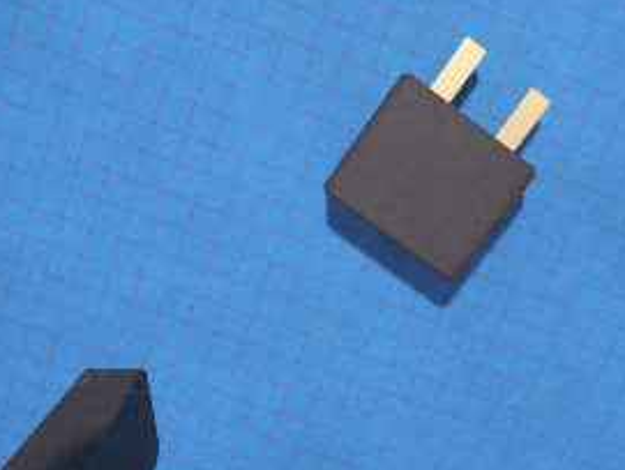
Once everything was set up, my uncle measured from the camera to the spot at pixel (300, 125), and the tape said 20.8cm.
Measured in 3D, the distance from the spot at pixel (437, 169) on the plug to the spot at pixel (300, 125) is 4.5cm.
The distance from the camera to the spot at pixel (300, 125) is 20.8cm.
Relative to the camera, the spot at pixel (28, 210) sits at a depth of 21.9cm.
